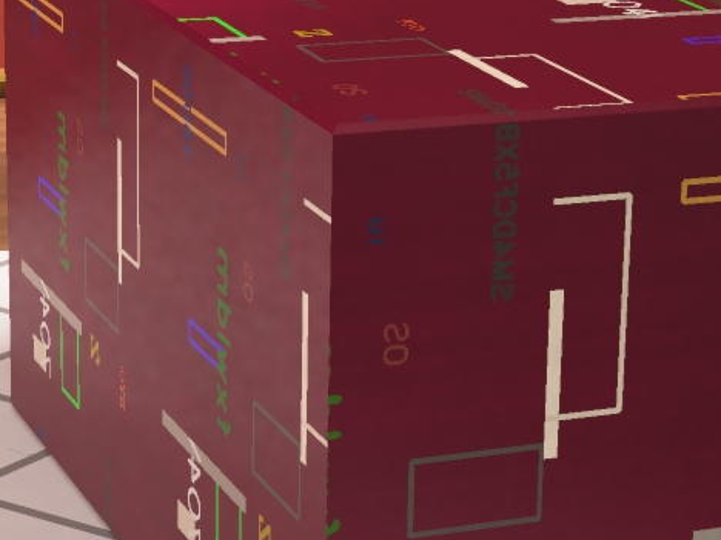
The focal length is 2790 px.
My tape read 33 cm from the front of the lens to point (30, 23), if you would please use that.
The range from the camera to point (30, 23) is 33 cm.
